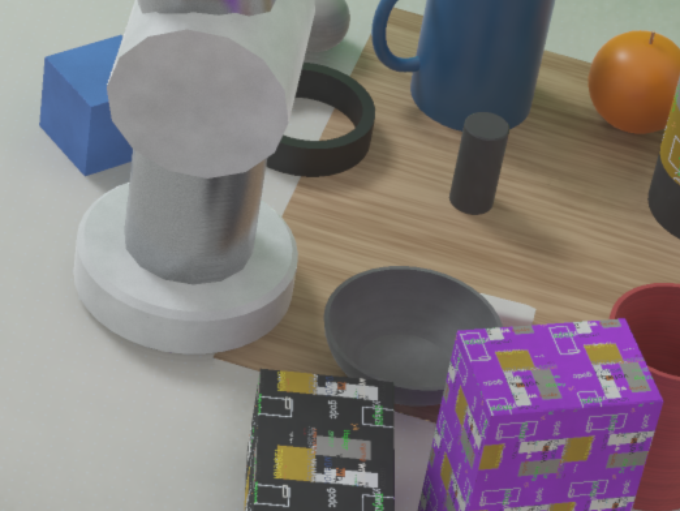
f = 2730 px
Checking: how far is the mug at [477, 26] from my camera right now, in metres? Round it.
~1.8 meters
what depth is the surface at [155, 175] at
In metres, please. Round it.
~1.6 meters
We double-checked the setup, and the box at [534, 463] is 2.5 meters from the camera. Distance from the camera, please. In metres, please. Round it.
2.5 meters
